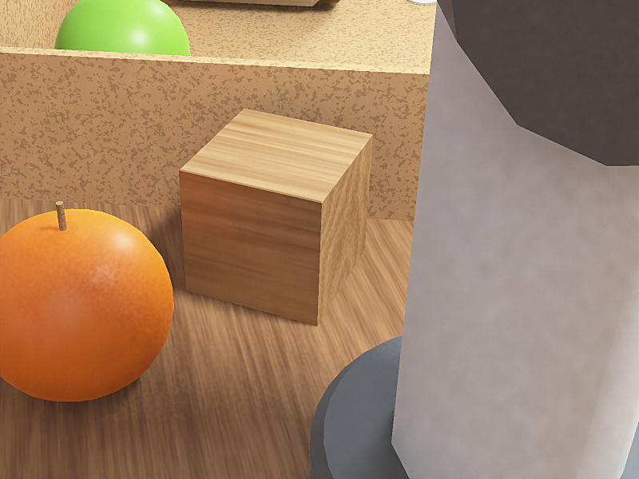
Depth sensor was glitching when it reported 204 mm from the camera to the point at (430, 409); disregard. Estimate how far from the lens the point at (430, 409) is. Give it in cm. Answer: roughly 24.5 centimeters
